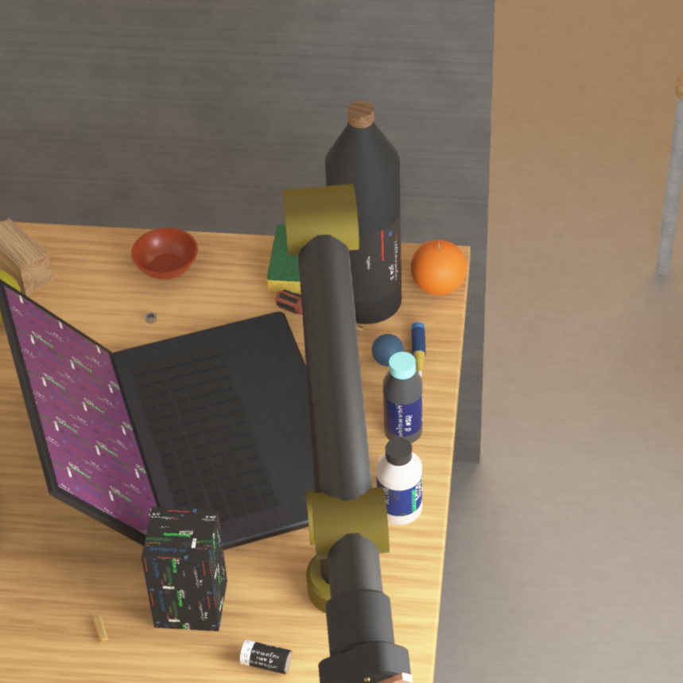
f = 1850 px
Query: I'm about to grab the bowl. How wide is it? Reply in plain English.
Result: The width of the bowl is 0.08 m.
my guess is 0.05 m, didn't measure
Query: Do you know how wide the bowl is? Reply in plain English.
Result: The width of the bowl is 0.08 m.
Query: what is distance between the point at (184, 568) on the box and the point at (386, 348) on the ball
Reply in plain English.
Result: As the crow flies, the point at (184, 568) on the box to the point at (386, 348) on the ball is 0.44 m.
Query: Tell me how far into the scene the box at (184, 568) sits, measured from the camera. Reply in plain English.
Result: In camera coordinates, the box at (184, 568) has a depth of 1.92 m.
